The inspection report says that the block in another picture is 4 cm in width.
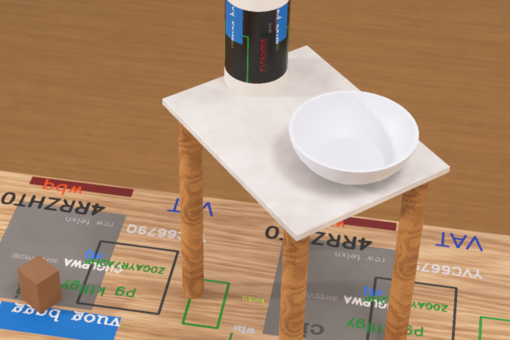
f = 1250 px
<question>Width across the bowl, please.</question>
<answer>Roughly 11 cm.</answer>
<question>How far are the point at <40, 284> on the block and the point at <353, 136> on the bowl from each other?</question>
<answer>Roughly 36 cm.</answer>
